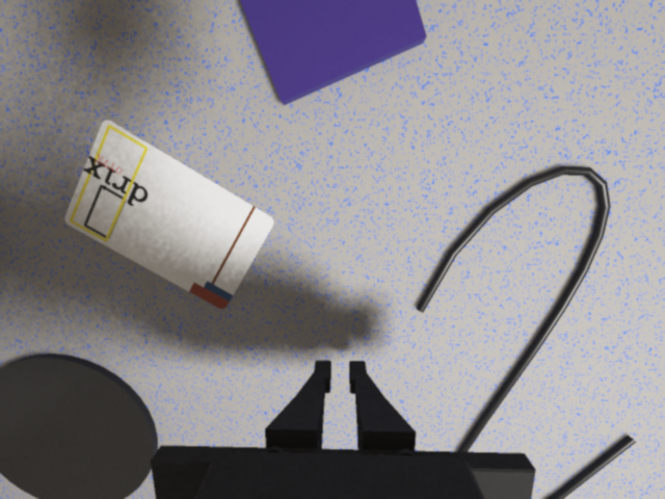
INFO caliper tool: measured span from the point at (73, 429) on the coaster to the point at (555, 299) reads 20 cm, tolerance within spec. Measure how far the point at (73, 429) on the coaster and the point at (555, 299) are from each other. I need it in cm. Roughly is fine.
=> 20 cm
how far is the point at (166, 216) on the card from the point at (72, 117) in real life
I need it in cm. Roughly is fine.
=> 4 cm
